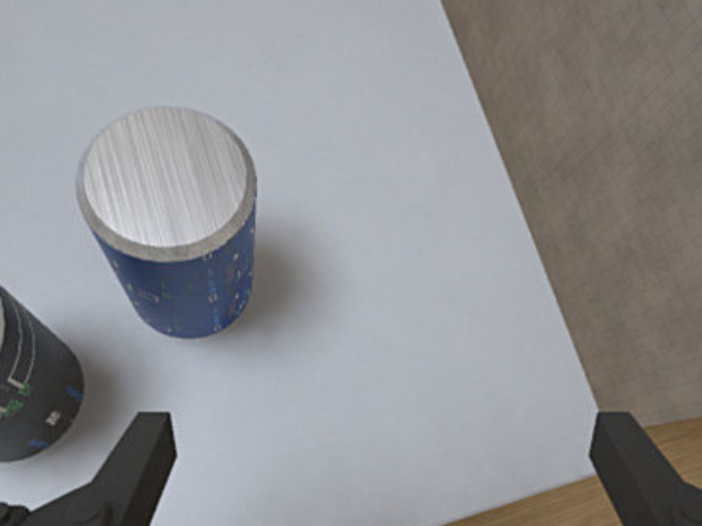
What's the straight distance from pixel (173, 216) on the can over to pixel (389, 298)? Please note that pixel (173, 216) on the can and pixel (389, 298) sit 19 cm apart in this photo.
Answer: 19 cm
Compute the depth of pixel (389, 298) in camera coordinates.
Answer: 41.8 cm
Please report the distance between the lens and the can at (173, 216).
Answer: 26.3 cm
